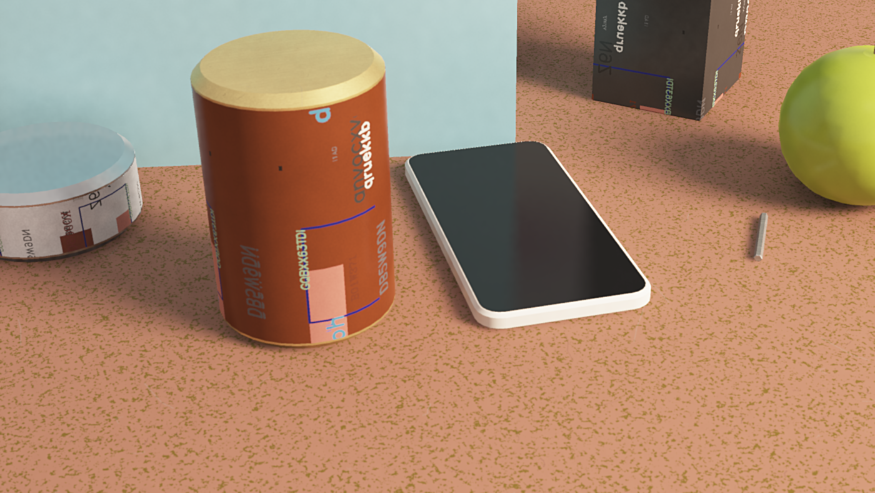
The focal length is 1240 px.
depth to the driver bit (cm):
56.2
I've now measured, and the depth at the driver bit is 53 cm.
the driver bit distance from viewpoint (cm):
53
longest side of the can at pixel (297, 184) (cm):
11.9
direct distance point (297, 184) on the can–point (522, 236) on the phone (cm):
12.8
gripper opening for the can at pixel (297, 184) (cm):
6.8
